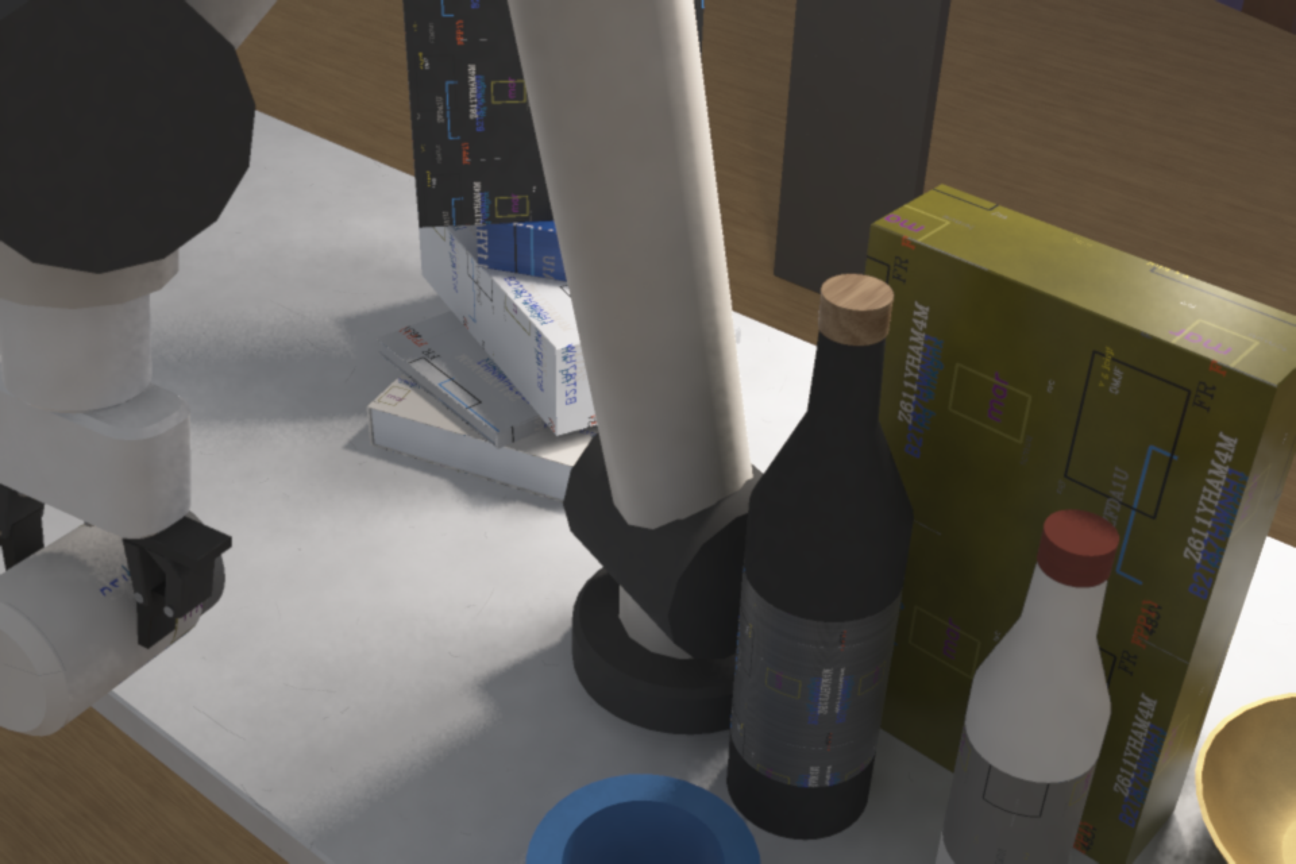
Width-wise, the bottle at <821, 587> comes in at 7.4 cm.
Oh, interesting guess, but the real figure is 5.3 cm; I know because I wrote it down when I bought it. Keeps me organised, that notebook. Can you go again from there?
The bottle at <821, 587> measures 5.3 cm across.
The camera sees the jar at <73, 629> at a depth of 42.8 cm.
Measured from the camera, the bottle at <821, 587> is 48.9 cm away.
